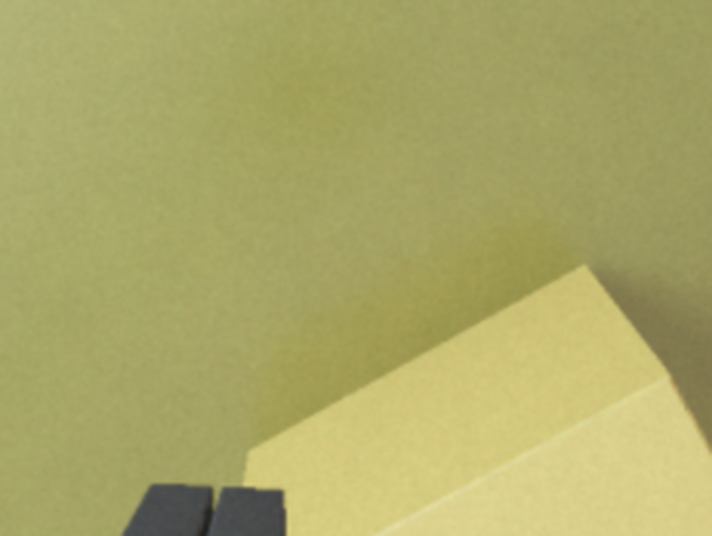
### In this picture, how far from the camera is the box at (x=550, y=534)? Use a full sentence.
Seen from the camera, the box at (x=550, y=534) lies at a depth of 10.3 inches.

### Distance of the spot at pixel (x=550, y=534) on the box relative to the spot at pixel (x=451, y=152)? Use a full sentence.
The direct distance between the spot at pixel (x=550, y=534) on the box and the spot at pixel (x=451, y=152) works out to 4.3 inches.

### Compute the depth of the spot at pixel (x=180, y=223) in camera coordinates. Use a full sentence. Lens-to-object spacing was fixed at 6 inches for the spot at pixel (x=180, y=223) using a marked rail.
The spot at pixel (x=180, y=223) has a depth from the camera of 6 inches.

